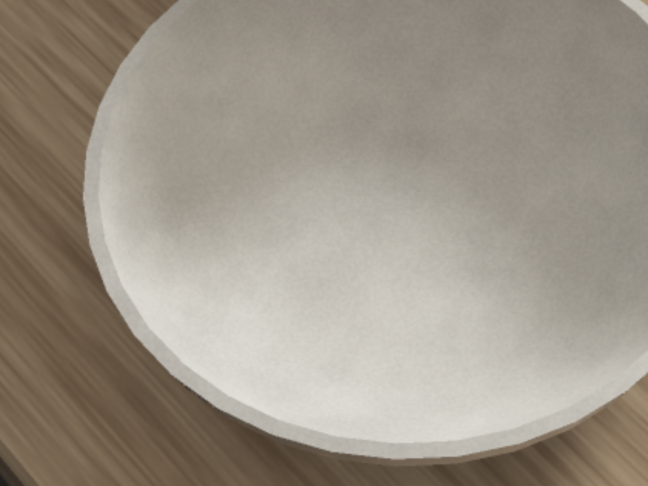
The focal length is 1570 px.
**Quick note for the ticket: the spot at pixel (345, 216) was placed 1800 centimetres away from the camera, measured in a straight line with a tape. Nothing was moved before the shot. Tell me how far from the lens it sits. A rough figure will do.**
That 1800 centimetres doesn't fit this picture. I'd estimate 34 centimetres.

